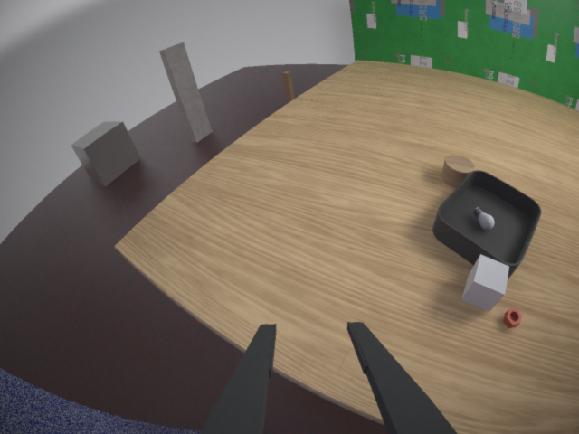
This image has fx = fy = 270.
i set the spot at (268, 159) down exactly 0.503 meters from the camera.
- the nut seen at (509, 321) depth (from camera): 0.199 meters
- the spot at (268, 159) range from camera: 0.503 meters
